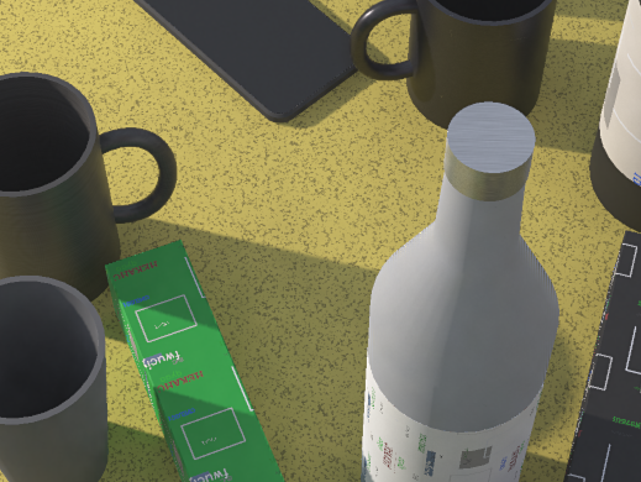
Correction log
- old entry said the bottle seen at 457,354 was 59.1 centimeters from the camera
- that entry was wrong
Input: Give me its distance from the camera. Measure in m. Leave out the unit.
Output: 0.607
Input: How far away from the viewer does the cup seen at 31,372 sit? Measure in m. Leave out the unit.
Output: 0.784
